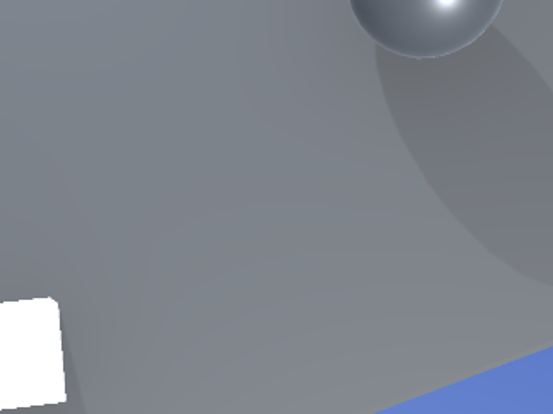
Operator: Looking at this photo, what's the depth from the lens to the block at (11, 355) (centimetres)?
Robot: around 30.8 cm
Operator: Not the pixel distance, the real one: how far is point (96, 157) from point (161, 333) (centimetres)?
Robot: around 6.9 cm
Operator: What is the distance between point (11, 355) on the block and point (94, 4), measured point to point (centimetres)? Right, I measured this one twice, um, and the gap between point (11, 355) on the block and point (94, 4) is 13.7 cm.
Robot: 13.7 cm
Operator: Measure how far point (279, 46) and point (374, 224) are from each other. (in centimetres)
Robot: around 7.7 cm
